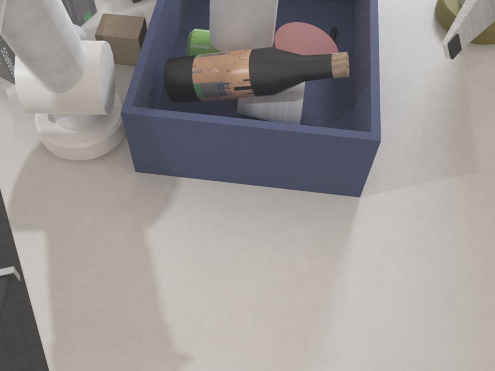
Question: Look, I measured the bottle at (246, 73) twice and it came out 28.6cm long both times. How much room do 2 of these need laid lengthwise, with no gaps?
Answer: That comes to 57.2cm.

